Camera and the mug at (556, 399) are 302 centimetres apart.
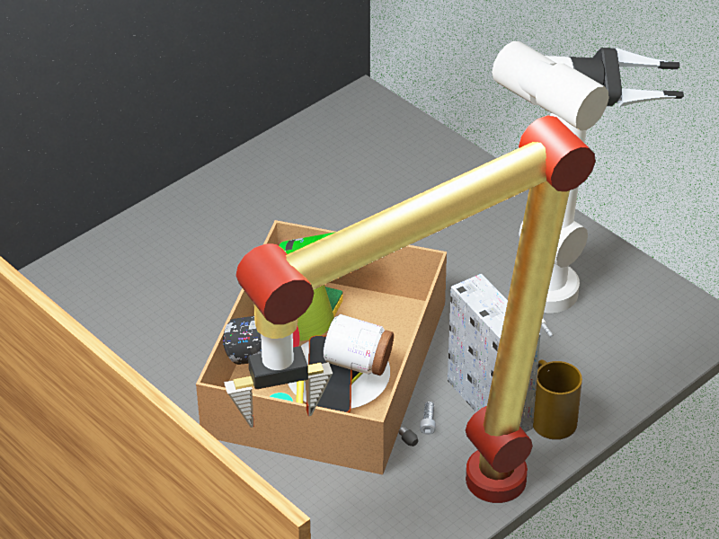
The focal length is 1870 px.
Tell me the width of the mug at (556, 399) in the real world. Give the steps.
Depth ≈ 302.0 cm (from the question)
Endpoints: (536, 398), (579, 402)
Apparent size = √((579 - 536)² + (402 - 398)²) = 43 px
Actual size = depth · apparent size / focal length = 302.0 · 43 / 1870 = 6.9 cm
